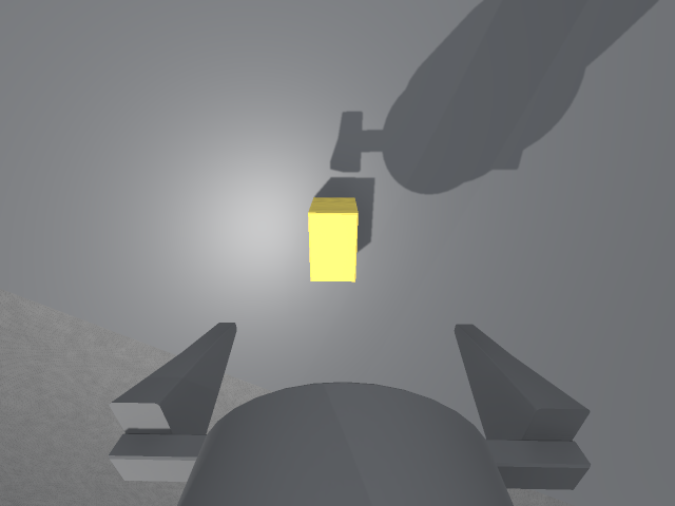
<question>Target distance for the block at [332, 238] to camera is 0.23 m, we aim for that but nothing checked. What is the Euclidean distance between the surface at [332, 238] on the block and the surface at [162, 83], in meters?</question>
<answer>0.157</answer>
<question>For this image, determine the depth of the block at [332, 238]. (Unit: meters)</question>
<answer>0.191</answer>
